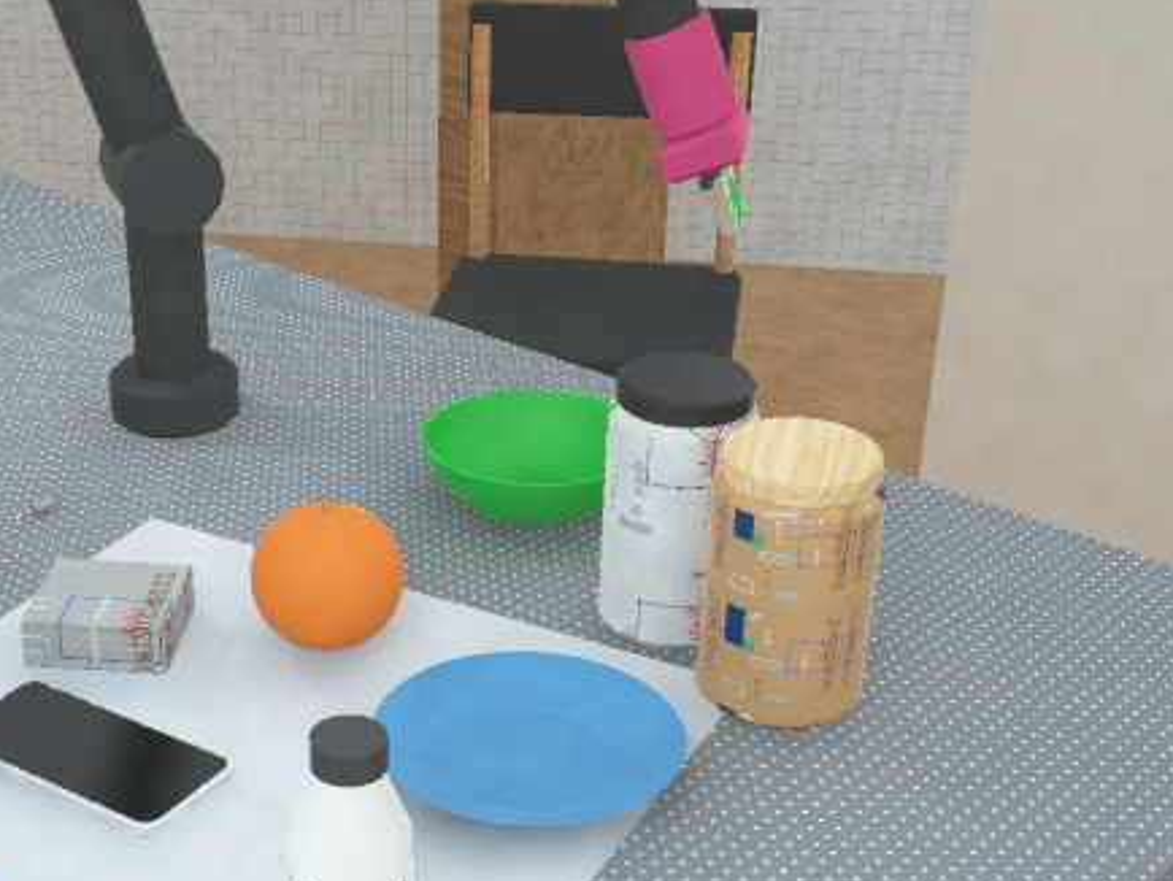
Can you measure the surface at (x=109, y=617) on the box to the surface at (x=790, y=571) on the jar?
358 millimetres
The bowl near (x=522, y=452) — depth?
1225 millimetres
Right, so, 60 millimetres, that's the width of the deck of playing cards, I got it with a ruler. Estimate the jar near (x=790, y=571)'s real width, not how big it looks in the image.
80 millimetres
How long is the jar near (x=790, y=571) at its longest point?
156 millimetres
